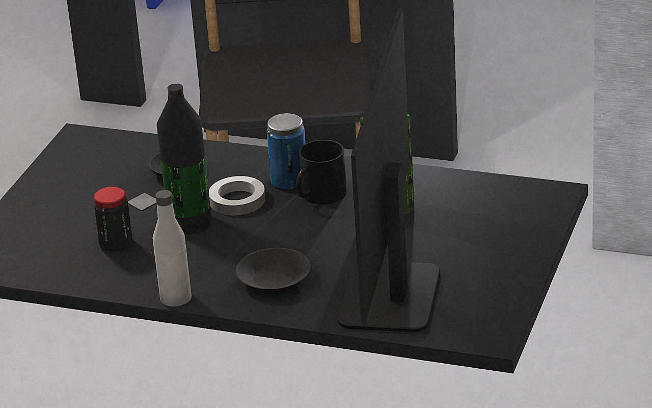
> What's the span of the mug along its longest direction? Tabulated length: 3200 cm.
3200 cm can't be right. It looks like about 14 cm.
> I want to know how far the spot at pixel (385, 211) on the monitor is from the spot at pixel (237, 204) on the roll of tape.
Roughly 49 cm
